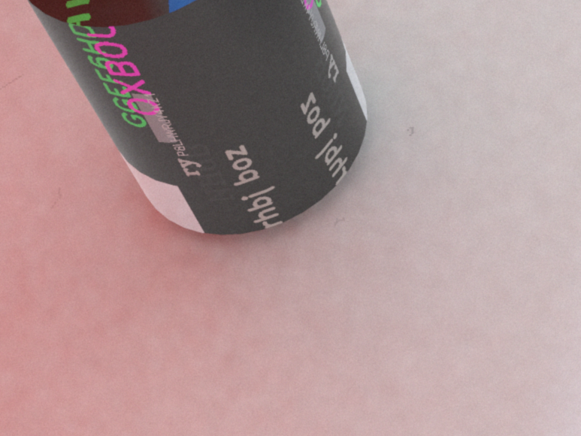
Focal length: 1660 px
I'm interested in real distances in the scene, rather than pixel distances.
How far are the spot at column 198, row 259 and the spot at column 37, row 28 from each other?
0.109 meters
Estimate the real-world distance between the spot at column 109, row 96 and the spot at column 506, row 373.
0.111 meters
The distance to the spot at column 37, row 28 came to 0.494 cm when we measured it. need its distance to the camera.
That 0.494 cm doesn't fit this picture. I'd estimate 0.494 meters.
